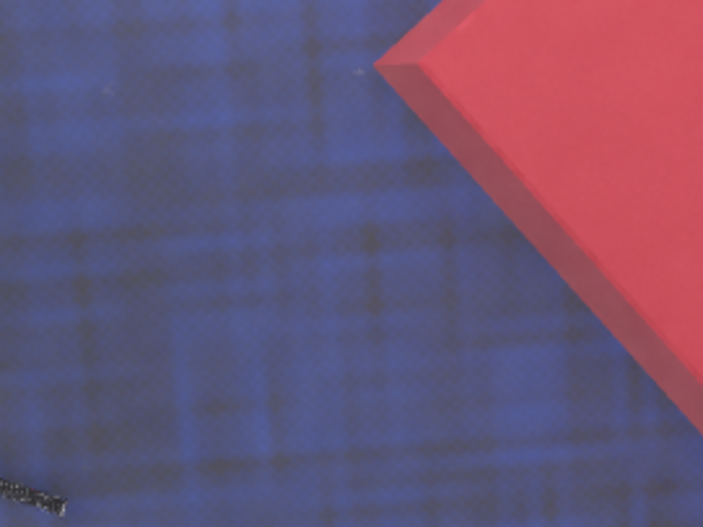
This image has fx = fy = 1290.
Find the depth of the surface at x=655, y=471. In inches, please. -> Roughly 10.2in
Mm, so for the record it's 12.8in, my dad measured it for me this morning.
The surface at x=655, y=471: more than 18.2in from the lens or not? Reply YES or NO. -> NO
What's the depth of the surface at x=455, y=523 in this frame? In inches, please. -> Roughly 12.7in
